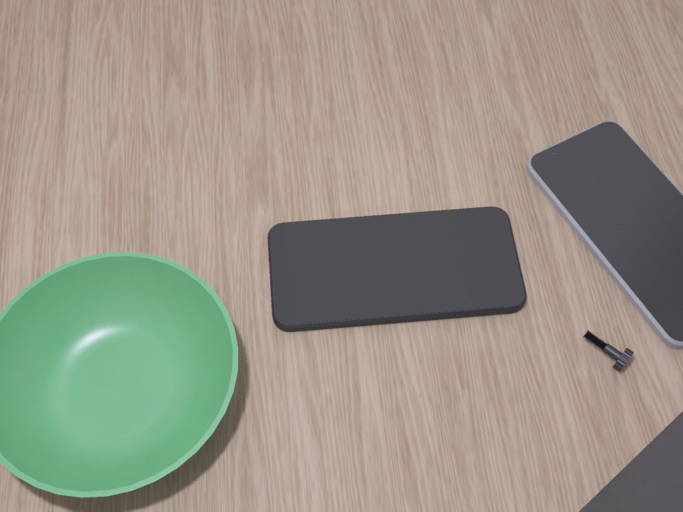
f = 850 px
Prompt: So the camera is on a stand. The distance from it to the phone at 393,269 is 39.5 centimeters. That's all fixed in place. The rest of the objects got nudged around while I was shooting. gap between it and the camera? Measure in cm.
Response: 39.5

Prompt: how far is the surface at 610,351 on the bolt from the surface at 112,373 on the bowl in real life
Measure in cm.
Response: 21.9

